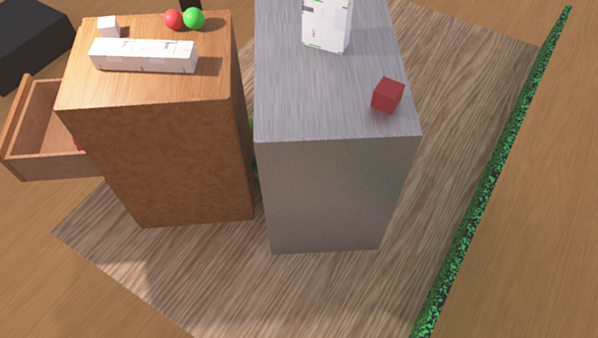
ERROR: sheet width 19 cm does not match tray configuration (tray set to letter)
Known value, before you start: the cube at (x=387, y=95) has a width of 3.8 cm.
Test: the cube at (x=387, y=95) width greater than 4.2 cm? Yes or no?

no

